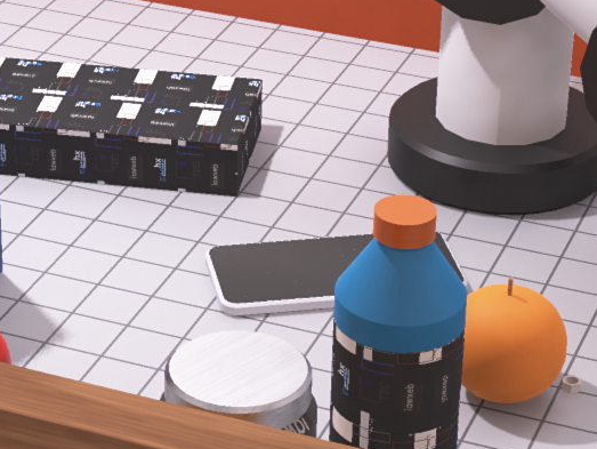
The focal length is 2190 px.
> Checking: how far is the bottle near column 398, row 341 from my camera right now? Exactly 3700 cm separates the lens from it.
Roughly 104.6 cm. The 3700 cm figure must have the wrong number or unit.
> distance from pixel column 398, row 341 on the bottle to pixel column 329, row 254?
24.8 cm
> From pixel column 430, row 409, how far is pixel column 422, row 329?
4.7 cm
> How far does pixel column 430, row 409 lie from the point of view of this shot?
106.9 cm
